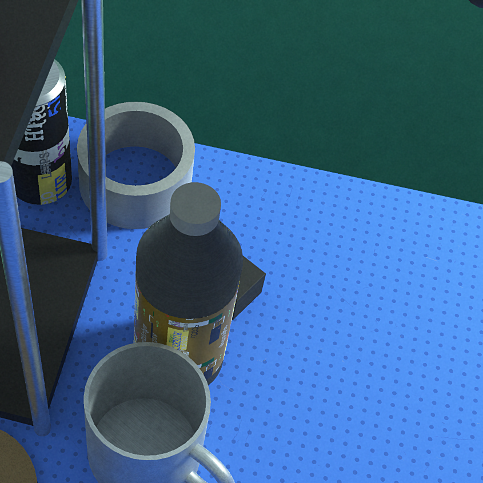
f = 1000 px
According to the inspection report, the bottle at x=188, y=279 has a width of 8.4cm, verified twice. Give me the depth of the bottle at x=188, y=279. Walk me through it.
Real size ≈ 8.4 cm (from the question)
Edge pixels: (136, 270), (237, 290)
Apparent size = sqrt((237 - 136)^2 + (290 - 270)^2) = 103 px
Distance = focal length * real size / apparent size = 1000 * 8.4 / 103 = 81.6 cm
